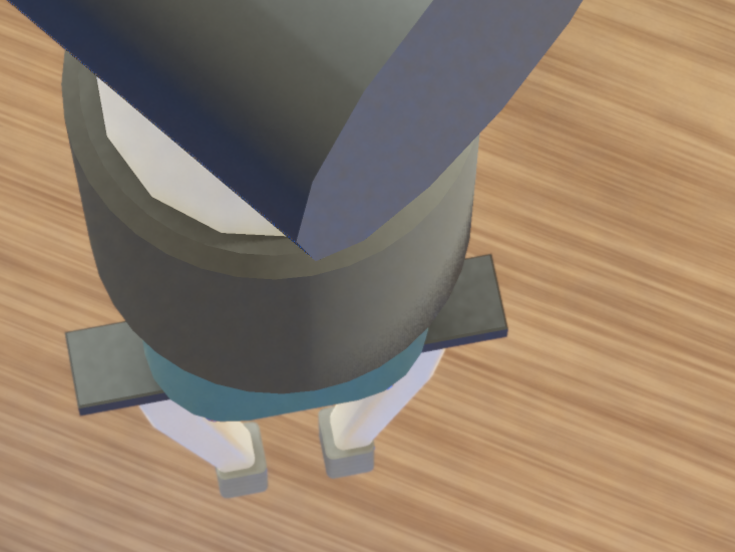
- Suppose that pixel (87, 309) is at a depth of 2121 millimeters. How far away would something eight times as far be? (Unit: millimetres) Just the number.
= 16968
